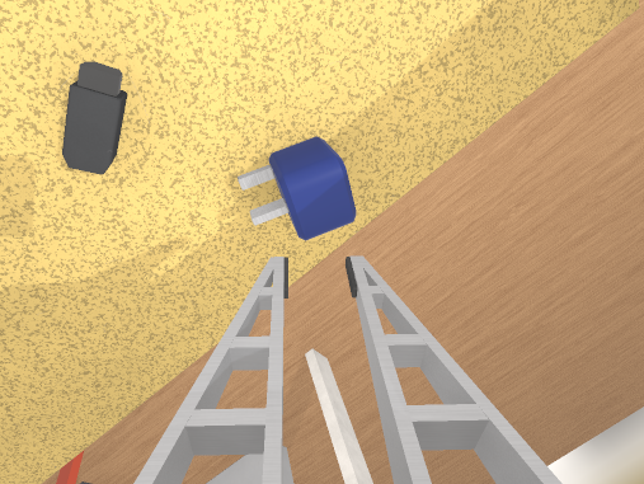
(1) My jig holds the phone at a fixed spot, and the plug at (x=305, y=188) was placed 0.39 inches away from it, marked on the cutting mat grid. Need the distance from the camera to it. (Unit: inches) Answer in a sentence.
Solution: Roughly 6 inches. The 0.39 inches figure must have the wrong number or unit.
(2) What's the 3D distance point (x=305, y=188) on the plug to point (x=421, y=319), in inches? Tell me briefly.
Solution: Estimated: 67 inches.
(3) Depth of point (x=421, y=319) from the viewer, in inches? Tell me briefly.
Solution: 69 inches or so.
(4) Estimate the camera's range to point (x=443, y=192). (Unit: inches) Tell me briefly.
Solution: Estimated at 53 inches.
